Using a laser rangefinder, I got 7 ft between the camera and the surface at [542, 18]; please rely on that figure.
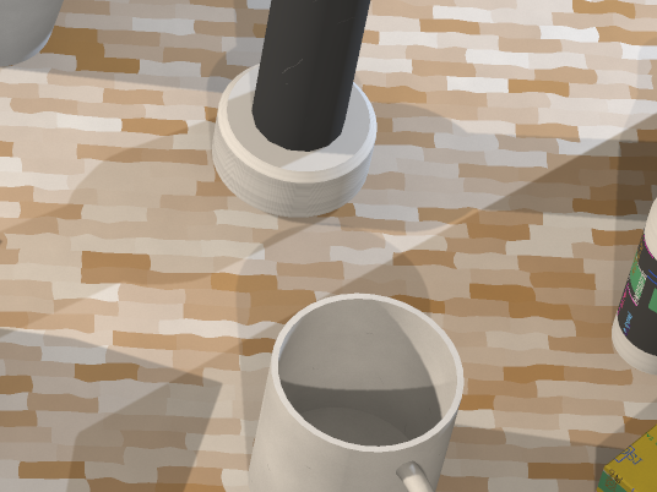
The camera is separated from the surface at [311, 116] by 6 ft.
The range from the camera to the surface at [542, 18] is 7 ft.
